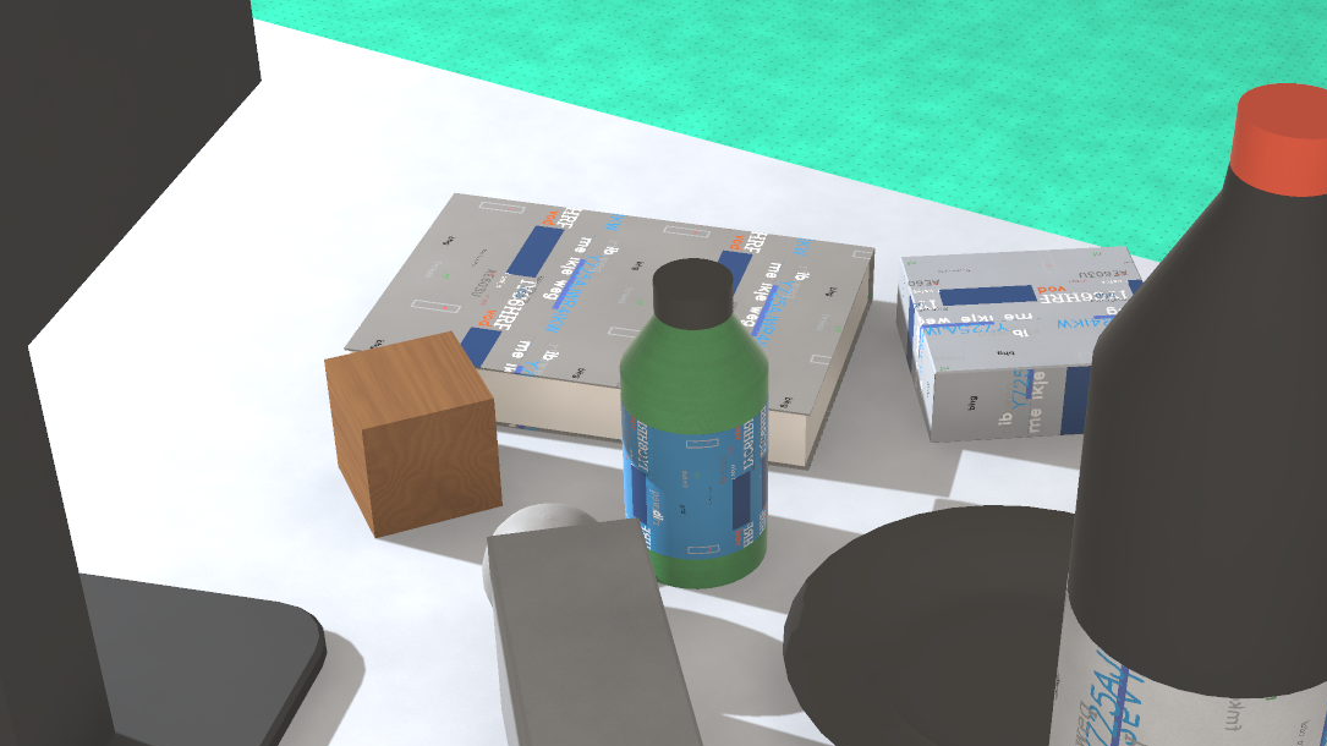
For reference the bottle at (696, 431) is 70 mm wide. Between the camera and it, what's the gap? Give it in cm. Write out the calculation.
Real size = 7.0 cm (from the question)
Endpoints: (621, 423), (767, 423)
Size in the image = 767 - 621 = 146 px
Focal length ≈ 2250 px
Distance from the camera = focal length · real size / size in the image = 2250 · 7.0 / 146 = 107.9 cm
